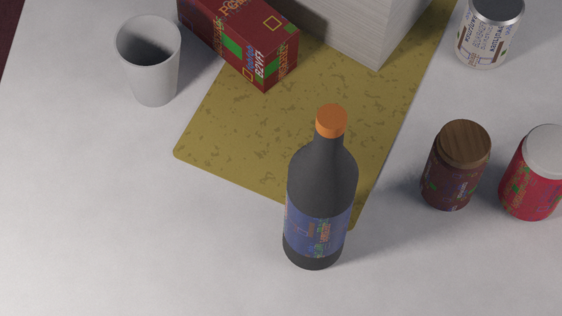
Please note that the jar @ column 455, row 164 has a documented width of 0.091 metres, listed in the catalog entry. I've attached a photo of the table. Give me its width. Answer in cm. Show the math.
Actual size = 9.1 cm (given)
So the width is 9.1 cm.
